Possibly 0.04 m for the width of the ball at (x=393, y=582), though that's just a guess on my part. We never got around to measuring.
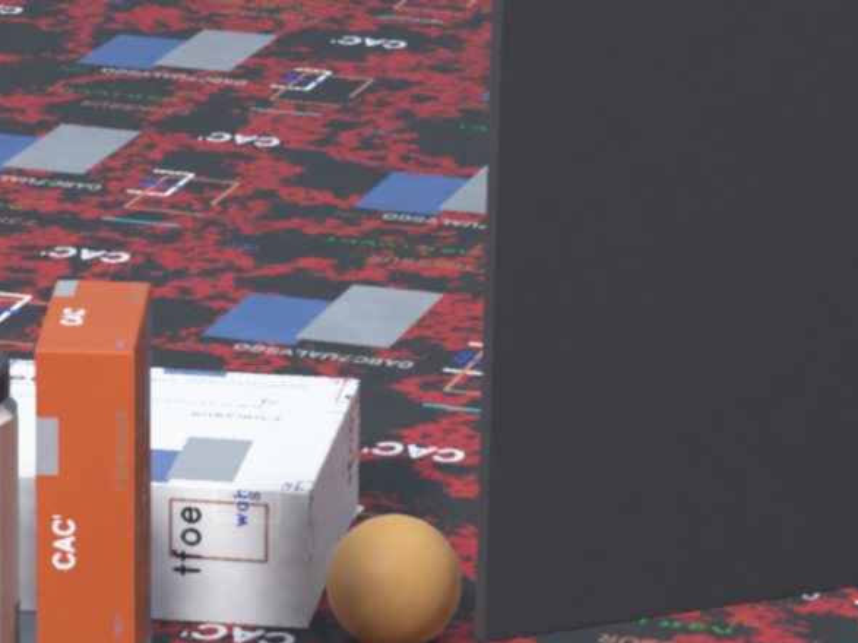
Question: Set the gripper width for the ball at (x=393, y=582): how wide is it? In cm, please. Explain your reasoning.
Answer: Distance from the camera ≈ 194.5 cm
Opposite edges: (334, 612), (454, 552)
Apparent size = √((454 - 334)² + (612 - 552)²) = 134 px
Focal length ≈ 4680 px
True size = distance from the camera × apparent size / focal length = 194.5 × 134 / 4680 = 5.6 cm
